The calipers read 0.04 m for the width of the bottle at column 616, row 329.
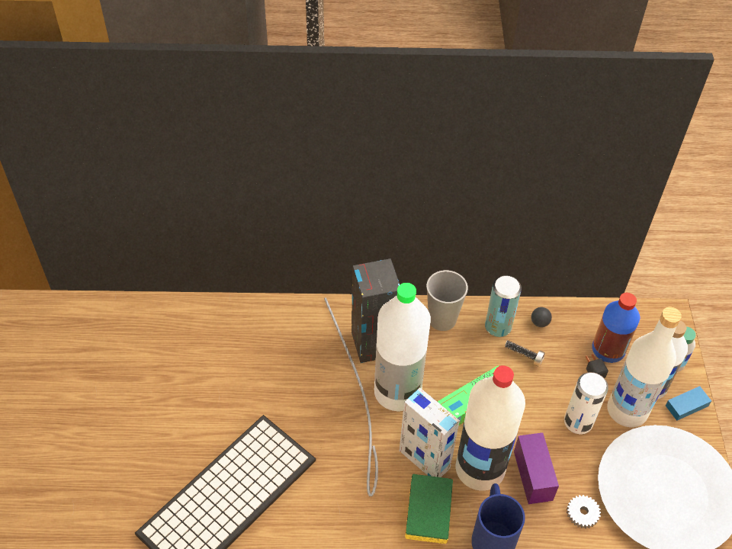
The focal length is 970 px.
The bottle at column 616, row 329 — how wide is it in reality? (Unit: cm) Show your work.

Actual size = 4.0 cm (from the question)
There's nothing to calculate: the width is 4.0 cm.
